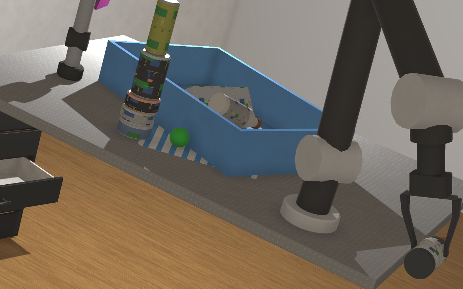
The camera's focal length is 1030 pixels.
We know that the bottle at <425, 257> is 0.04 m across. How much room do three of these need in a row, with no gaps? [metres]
0.12 m
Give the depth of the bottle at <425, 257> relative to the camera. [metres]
1.4 m
